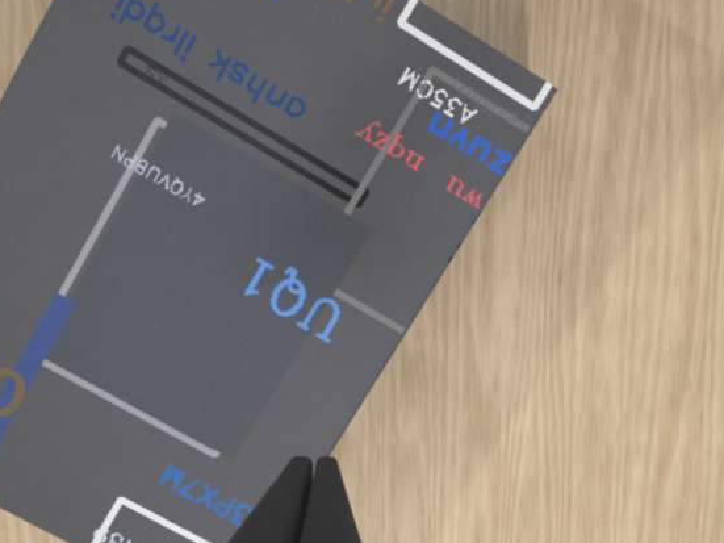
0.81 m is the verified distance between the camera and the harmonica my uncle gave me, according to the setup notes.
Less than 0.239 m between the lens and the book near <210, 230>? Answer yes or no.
yes
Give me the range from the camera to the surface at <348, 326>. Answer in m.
about 0.212 m
